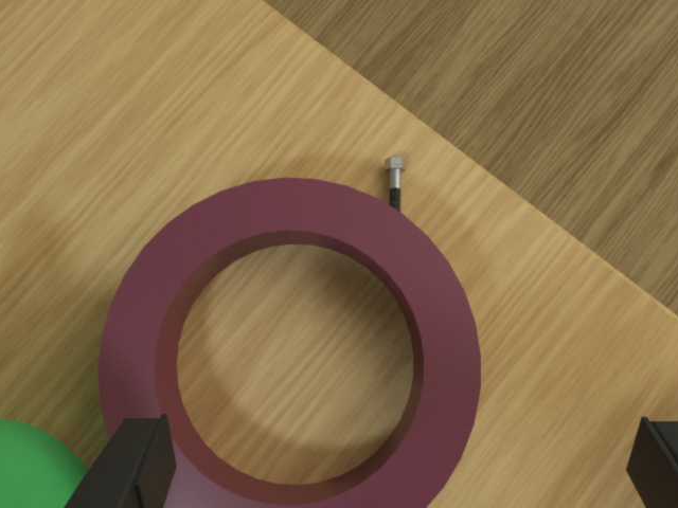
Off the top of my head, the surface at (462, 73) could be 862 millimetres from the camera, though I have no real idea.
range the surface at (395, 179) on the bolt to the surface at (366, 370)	63 millimetres
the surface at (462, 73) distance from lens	953 millimetres
